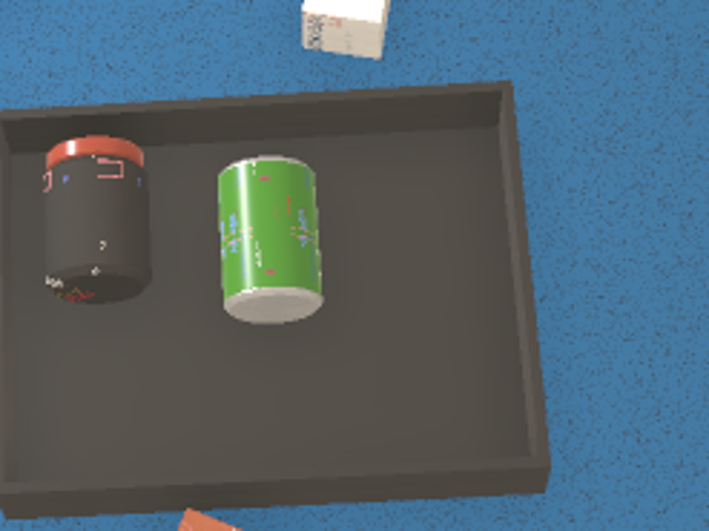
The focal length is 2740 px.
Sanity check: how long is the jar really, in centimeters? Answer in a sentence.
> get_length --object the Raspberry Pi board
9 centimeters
My estimate is 12 centimeters.
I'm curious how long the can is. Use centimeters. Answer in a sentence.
It comes to about 12 centimeters.
